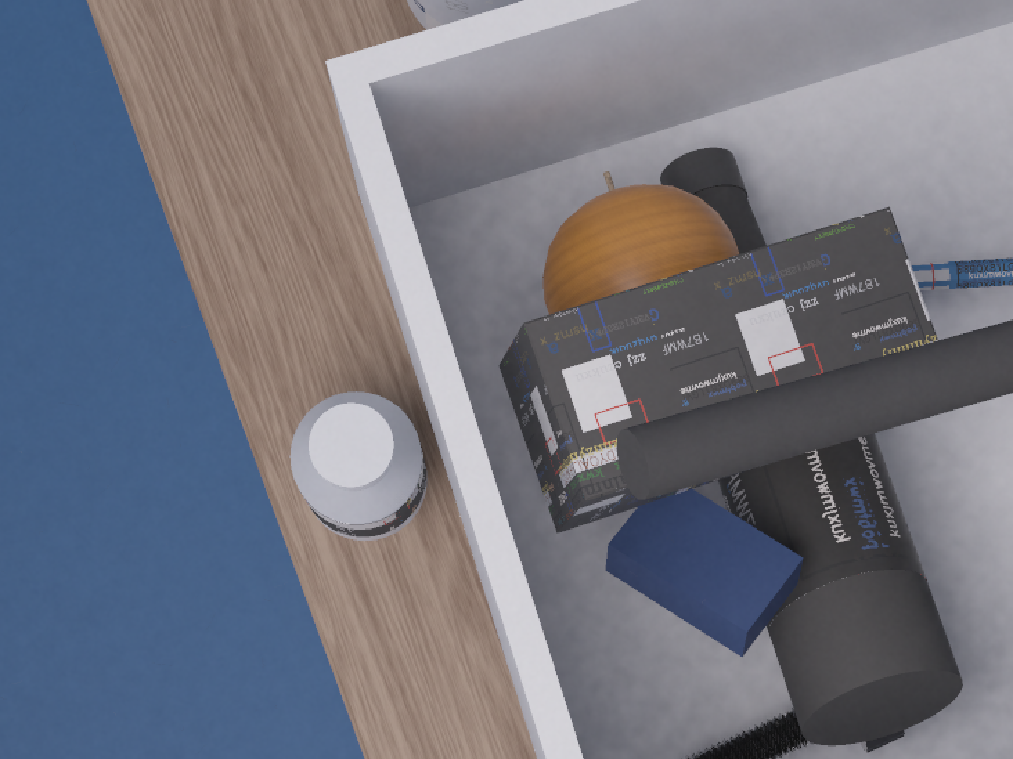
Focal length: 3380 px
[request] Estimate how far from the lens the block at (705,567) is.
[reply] 1176 mm.
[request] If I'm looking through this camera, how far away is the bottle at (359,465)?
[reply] 1192 mm.
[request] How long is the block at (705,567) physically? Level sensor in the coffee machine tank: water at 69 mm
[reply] 62 mm.
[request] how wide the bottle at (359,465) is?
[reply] 46 mm.
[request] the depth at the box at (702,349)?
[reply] 1123 mm.
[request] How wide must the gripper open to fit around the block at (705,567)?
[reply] 41 mm.
